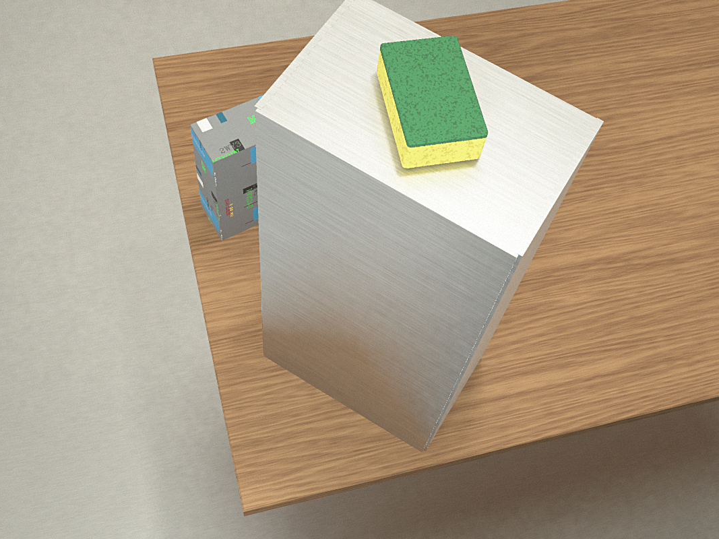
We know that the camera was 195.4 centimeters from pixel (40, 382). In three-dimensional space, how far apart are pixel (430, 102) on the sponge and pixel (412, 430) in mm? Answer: 524 mm
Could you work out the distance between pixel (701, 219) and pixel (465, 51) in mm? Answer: 717 mm
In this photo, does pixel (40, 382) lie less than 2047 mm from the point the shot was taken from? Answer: yes
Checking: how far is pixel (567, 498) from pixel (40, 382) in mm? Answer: 1112 mm
